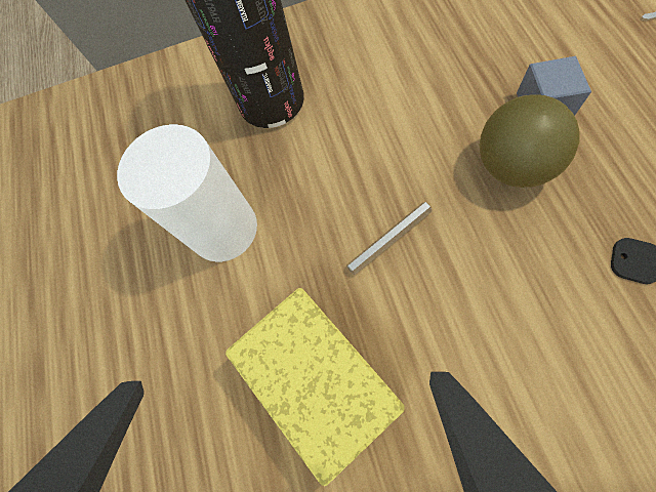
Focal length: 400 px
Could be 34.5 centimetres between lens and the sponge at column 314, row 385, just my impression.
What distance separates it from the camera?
21.7 centimetres

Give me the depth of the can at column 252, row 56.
24.7 centimetres

